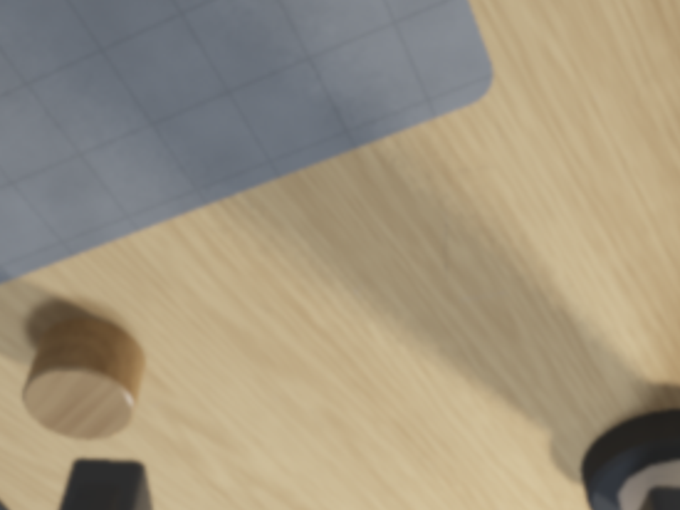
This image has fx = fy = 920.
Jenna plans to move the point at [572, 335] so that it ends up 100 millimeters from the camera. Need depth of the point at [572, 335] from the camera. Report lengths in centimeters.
44
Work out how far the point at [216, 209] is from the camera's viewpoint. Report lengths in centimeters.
39.5
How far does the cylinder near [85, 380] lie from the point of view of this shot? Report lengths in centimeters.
41.4
